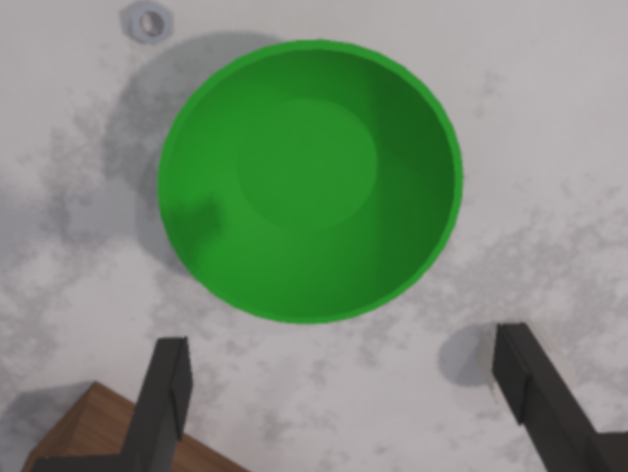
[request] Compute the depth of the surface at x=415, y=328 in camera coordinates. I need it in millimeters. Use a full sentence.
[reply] The z-distance from the camera to the surface at x=415, y=328 is 265 mm.
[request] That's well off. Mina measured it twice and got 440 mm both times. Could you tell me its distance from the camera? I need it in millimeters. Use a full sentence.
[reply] In camera coordinates, the surface at x=415, y=328 has a depth of 440 mm.
